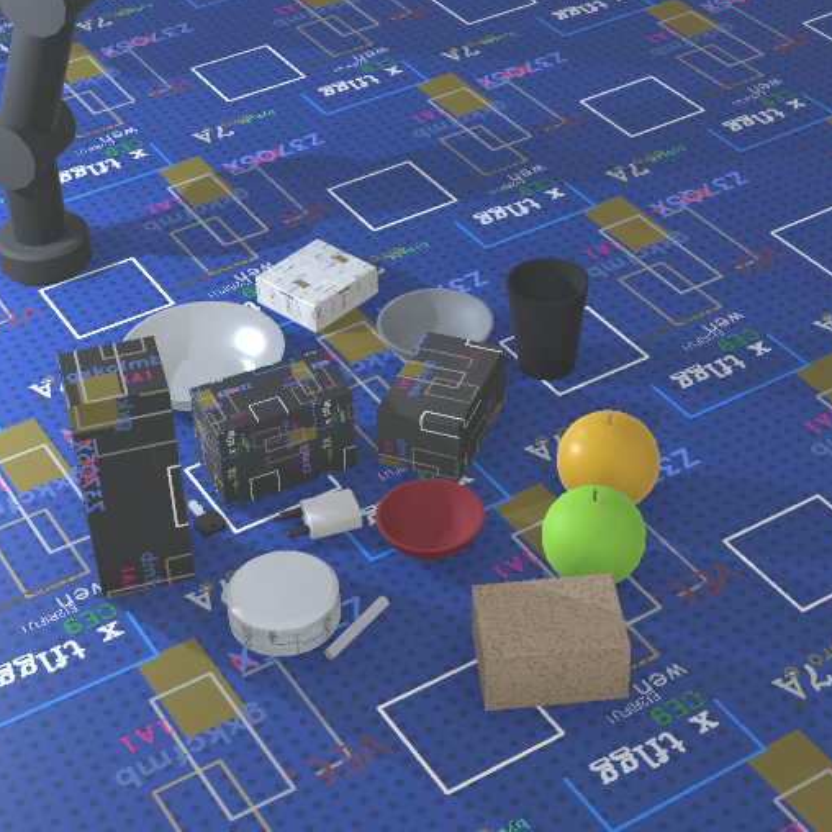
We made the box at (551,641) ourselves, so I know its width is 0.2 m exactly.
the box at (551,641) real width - 0.2 m.
